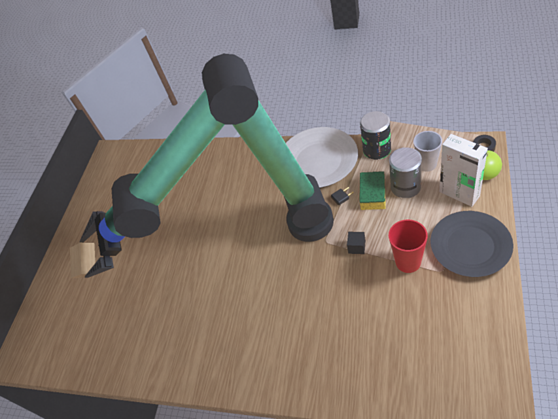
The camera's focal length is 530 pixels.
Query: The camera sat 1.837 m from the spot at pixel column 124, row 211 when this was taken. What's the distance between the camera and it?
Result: 1.837 m
